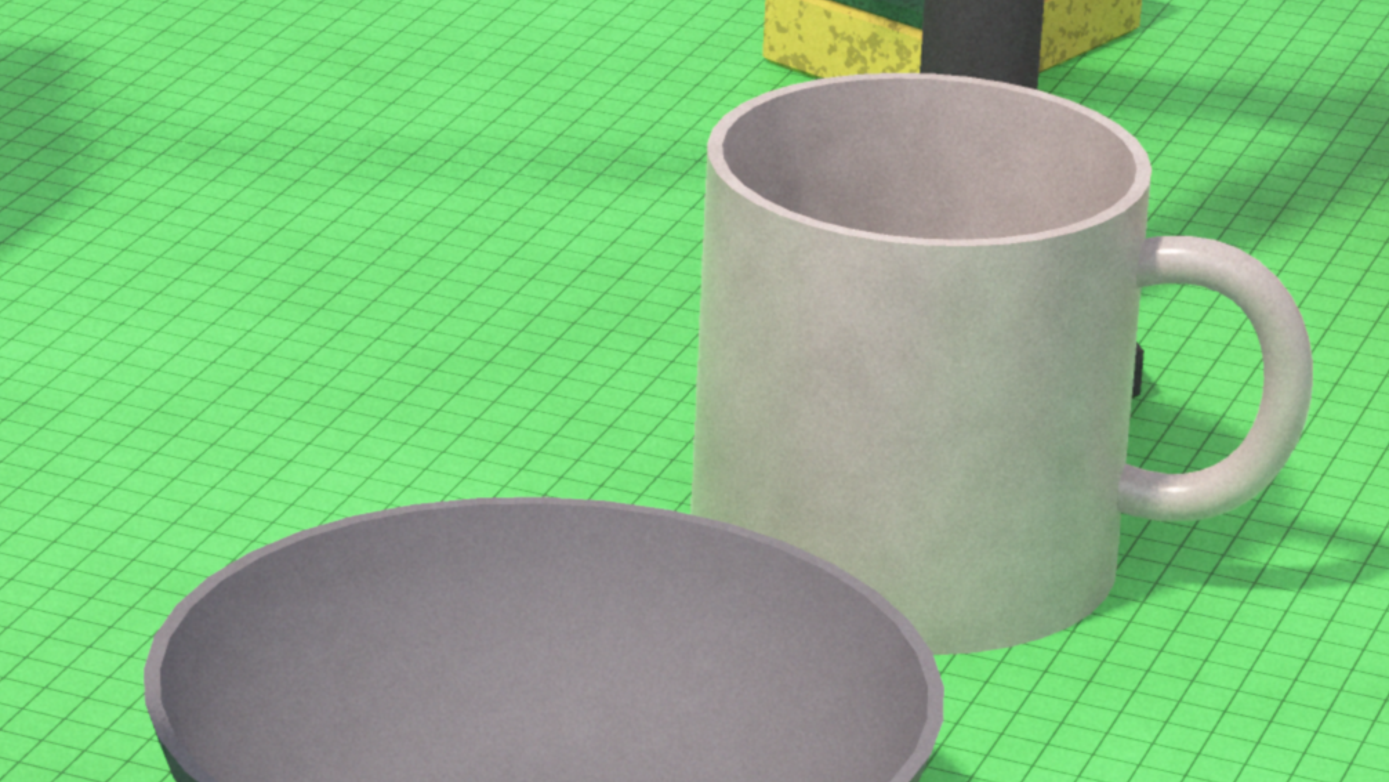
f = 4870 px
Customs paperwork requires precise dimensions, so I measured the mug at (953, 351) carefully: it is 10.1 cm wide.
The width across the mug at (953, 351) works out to 10.1 cm.
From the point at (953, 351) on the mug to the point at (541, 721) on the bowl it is 8.9 cm.
